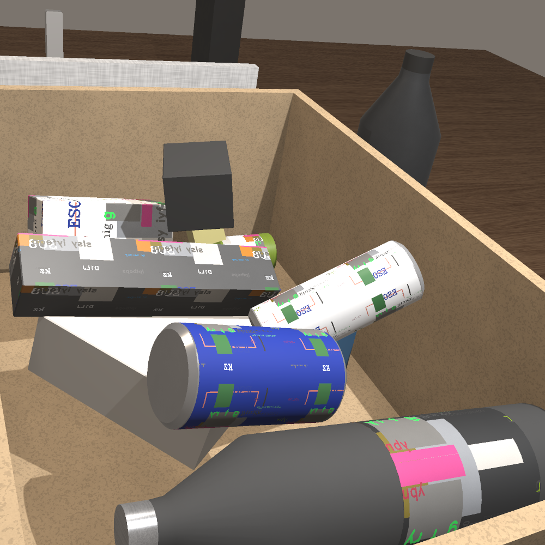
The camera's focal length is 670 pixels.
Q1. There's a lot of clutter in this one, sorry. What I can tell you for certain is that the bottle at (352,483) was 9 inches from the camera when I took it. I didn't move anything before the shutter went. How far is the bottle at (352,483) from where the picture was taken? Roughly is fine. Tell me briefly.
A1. The camera is 9 inches from the bottle at (352,483).

